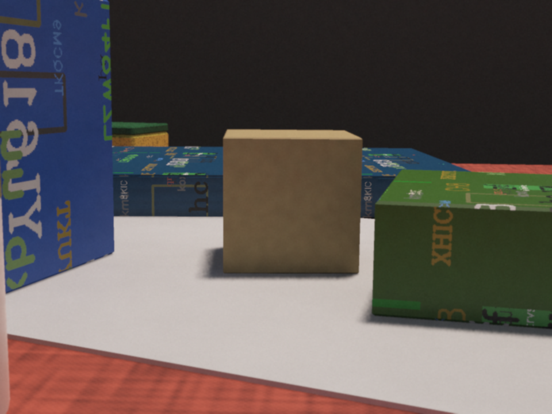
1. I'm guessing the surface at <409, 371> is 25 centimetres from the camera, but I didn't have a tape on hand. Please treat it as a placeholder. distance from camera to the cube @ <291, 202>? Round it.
25 centimetres
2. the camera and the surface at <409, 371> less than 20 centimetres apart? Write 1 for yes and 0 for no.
1
